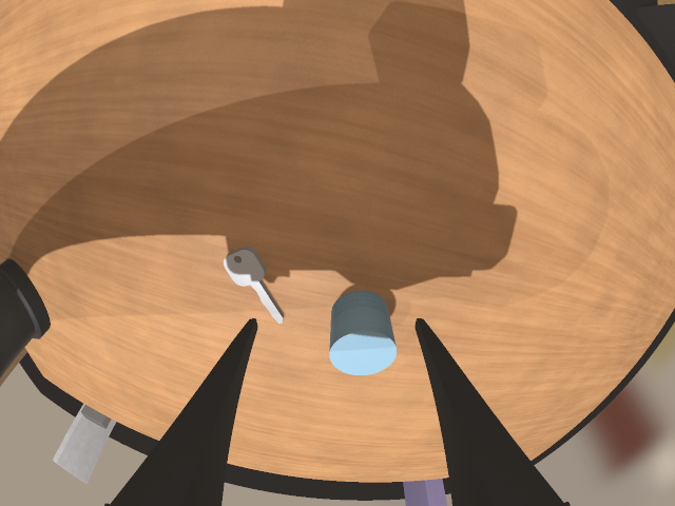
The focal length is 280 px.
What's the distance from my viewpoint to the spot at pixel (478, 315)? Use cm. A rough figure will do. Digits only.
15
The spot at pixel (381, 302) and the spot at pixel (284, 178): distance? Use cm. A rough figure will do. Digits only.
8
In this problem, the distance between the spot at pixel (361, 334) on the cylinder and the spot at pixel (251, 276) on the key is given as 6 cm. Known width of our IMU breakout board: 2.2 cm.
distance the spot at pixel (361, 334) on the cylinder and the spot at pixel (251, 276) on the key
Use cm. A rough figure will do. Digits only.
6
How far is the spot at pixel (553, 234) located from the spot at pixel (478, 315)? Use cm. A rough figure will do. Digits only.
7
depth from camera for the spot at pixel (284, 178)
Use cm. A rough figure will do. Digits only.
11
